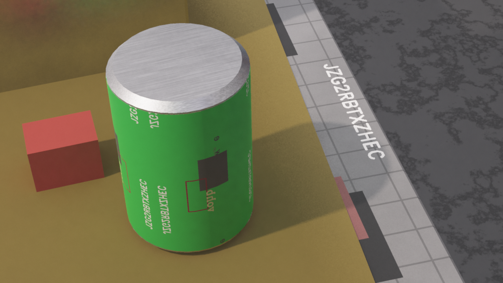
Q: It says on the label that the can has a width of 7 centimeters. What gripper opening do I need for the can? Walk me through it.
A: Physical span: about 7.0 cm (given)
No estimate is needed, so the answer is 7.0 cm.
